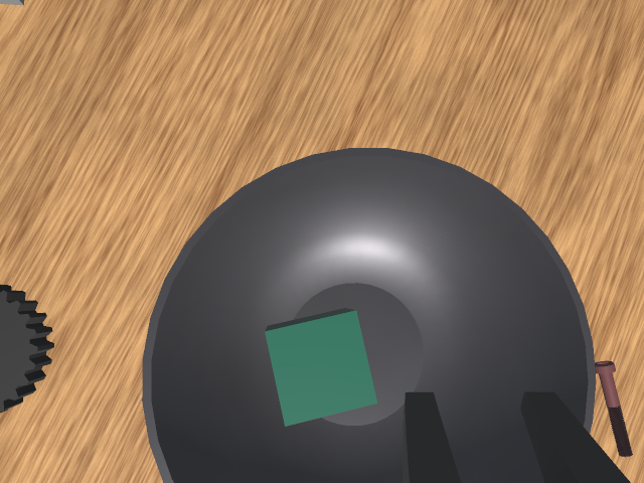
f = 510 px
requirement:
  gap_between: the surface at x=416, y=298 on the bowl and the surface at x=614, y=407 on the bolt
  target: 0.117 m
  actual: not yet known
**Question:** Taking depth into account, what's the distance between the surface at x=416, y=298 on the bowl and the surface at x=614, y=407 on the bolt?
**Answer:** I'd say 0.104 m.

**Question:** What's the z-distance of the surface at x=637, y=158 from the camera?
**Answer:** About 0.258 m.

